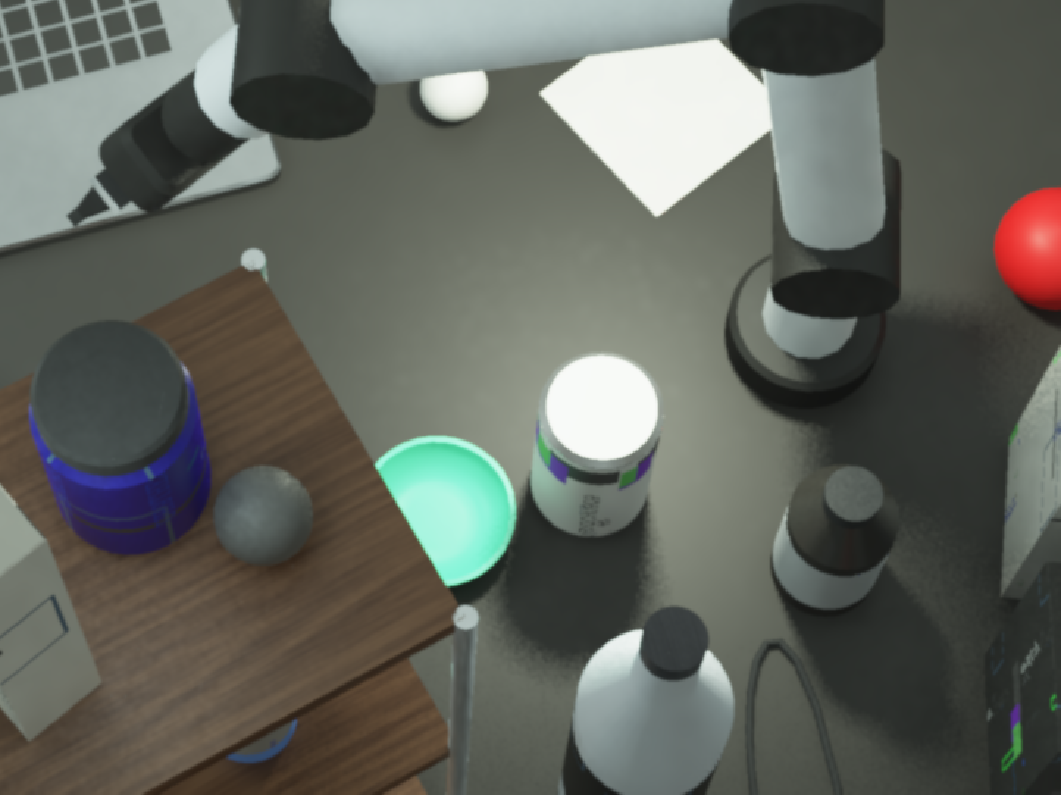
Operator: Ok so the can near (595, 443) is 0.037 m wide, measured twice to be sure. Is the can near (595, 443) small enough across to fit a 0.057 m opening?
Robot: Yes.
